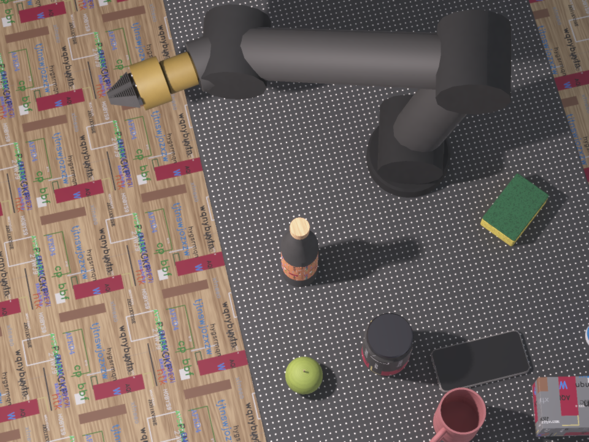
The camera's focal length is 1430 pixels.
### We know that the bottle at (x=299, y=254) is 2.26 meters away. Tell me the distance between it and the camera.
The camera sees the bottle at (x=299, y=254) at a depth of 2.26 meters.

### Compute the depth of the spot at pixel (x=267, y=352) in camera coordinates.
The range from the camera to the spot at pixel (x=267, y=352) is 2.37 meters.

